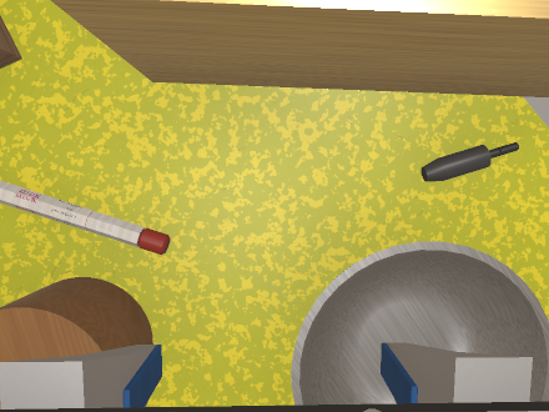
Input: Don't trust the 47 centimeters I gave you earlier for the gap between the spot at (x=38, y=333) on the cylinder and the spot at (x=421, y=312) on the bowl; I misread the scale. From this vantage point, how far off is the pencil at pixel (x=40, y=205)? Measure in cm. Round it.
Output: roughly 17 centimeters
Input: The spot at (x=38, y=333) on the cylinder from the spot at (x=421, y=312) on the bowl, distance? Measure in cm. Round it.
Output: roughly 14 centimeters
